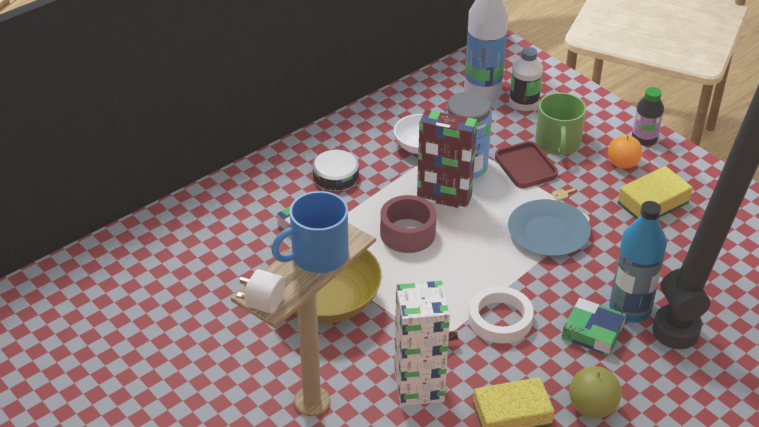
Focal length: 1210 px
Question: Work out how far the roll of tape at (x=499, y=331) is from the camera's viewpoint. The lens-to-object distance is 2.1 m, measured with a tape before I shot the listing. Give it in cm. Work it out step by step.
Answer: Depth ≈ 210.0 cm (from the question)
Answer: 210.0 cm
